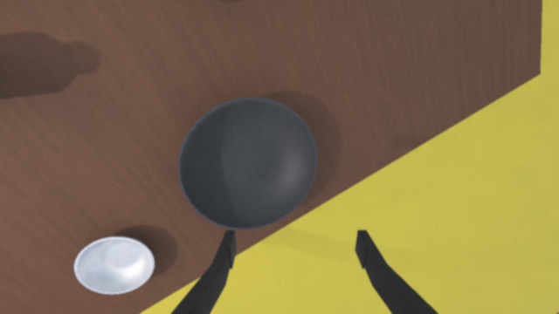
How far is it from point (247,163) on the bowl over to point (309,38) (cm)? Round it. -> Approximately 21 centimeters
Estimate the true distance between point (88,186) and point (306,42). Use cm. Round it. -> Approximately 36 centimeters
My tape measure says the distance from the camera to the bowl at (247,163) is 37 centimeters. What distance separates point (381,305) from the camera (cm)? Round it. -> Approximately 191 centimeters
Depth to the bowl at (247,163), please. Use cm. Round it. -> 37 centimeters
